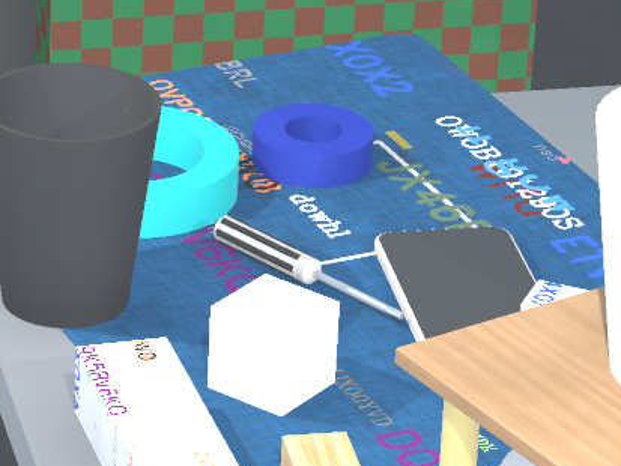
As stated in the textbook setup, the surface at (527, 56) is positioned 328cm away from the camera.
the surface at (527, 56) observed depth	328cm
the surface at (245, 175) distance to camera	206cm
